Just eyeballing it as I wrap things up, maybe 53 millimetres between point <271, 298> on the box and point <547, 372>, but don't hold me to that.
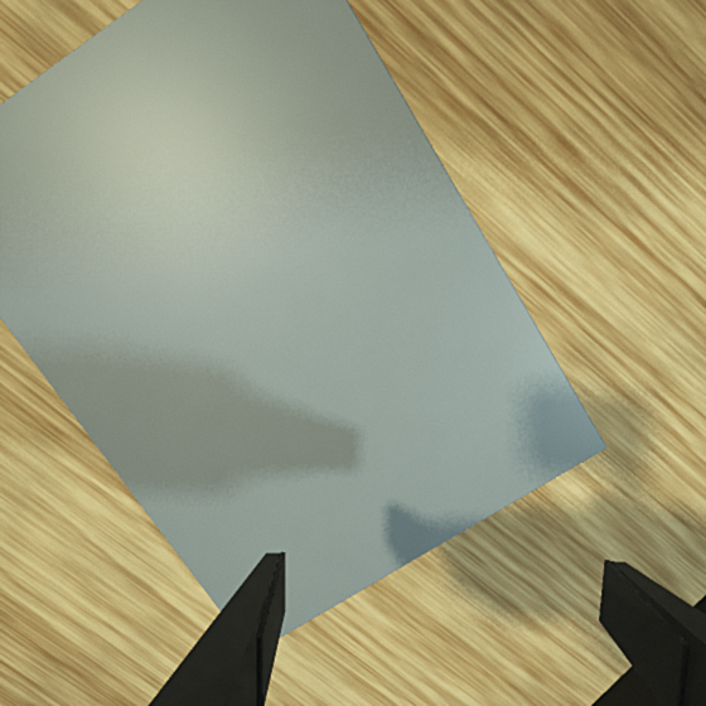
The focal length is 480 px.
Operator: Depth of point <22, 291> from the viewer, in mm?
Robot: About 197 millimetres
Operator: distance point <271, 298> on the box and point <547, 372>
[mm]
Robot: About 120 millimetres
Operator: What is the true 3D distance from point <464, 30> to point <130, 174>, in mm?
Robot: About 170 millimetres
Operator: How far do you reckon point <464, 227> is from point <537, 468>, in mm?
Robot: About 108 millimetres
